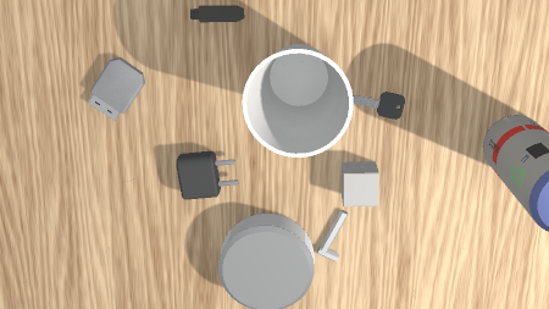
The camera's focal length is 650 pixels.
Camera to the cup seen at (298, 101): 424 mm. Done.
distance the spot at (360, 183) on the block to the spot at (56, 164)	204 mm
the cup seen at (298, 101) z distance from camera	424 mm
